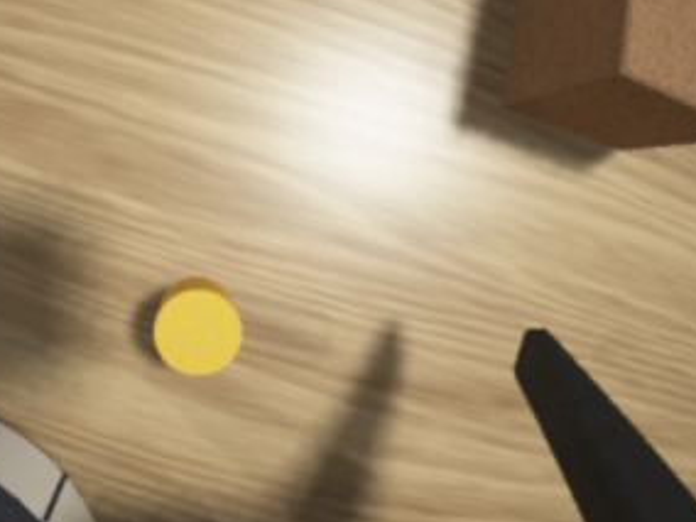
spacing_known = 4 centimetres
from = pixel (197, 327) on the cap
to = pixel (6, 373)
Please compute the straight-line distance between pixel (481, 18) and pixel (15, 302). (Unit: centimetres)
10cm

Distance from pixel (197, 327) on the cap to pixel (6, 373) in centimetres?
4cm

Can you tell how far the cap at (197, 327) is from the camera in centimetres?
9.3cm

